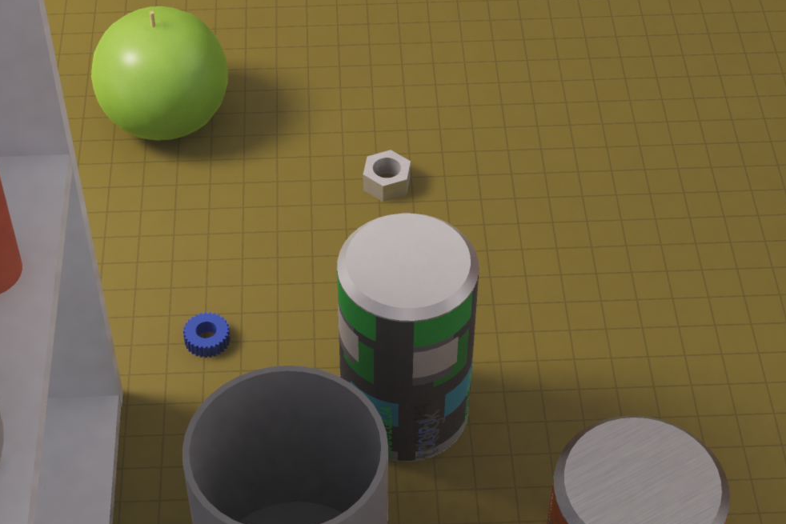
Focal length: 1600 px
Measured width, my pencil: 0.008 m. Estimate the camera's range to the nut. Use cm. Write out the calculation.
True size ≈ 2.6 cm
Opposite edges: (363, 176), (409, 176)
Size in pixels = 409 - 363 = 46 px
Distance = focal length · true size / size in pixels = 1600 · 2.6 / 46 = 90.4 cm
